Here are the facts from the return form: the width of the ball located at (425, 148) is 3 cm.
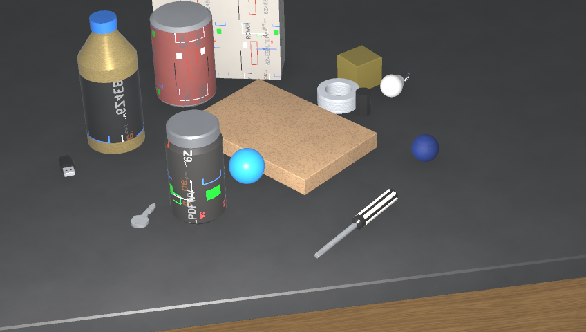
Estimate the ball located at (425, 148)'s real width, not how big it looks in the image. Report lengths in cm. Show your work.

Actual span = 3.0 cm (your figure)
There's nothing to calculate: the width is 3.0 cm.
